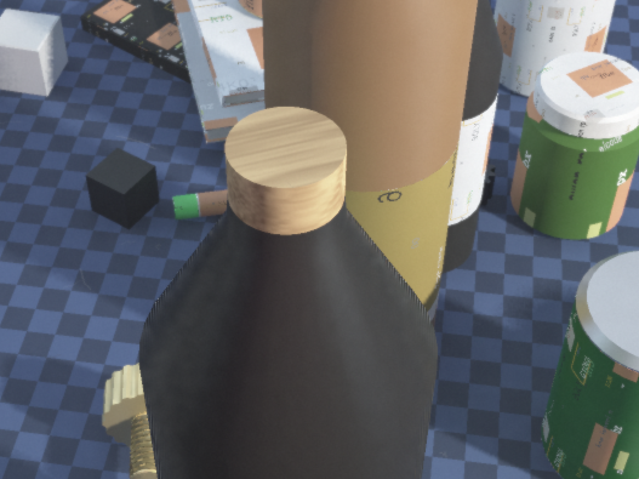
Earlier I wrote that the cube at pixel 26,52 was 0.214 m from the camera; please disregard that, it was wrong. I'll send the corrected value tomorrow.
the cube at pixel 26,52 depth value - 0.761 m.
